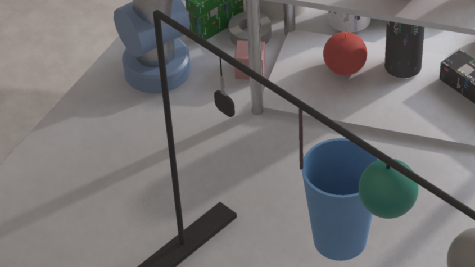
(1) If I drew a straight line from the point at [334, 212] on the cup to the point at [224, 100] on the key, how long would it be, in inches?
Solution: 6.5
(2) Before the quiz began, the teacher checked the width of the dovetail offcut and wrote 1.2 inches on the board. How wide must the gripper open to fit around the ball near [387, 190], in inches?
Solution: 2.1
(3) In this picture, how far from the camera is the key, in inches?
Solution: 51.3
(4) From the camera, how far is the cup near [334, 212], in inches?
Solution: 49.7
